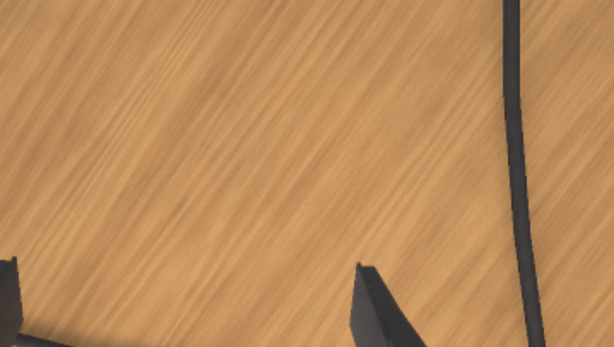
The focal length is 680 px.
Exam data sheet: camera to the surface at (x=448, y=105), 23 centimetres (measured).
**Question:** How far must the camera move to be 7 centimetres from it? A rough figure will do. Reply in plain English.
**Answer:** That comes to 16 centimetres.

